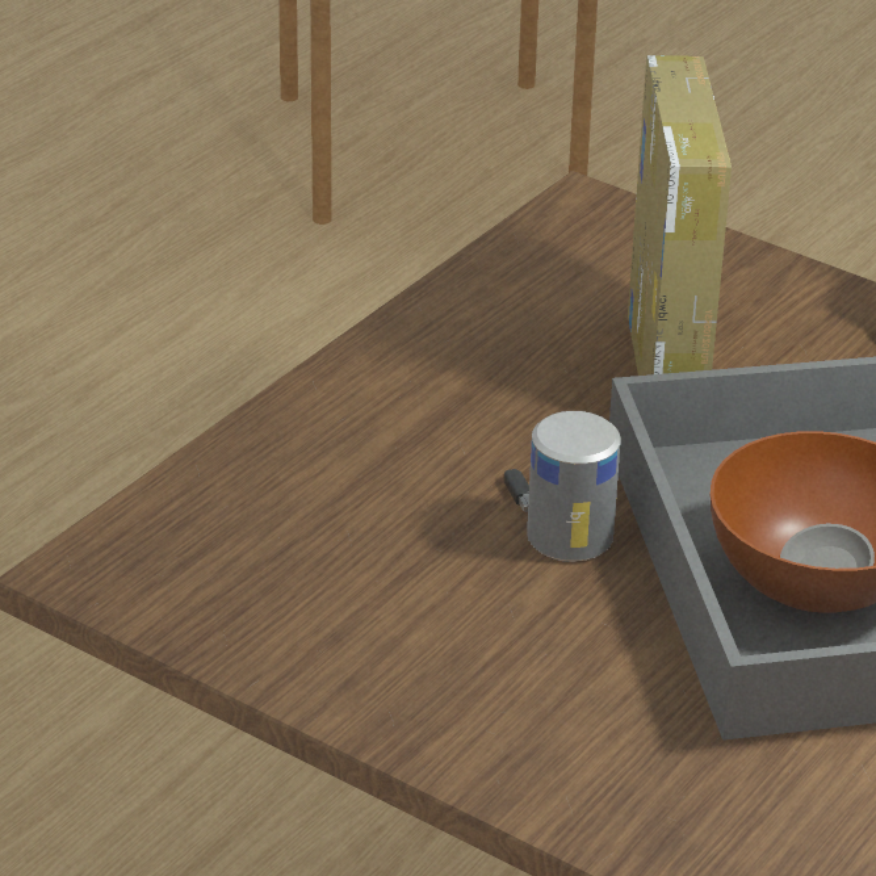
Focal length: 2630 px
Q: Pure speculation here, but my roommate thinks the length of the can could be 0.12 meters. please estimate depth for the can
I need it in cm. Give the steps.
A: Actual span ~ 12.6 cm
Edges: (567, 561), (578, 412)
Span in pixels = sqrt((578 - 567)**2 + (561 - 412)**2) = 149 px
Depth = focal length * actual span / span in pixels = 2630 * 12.6 / 149 = 222.4 cm
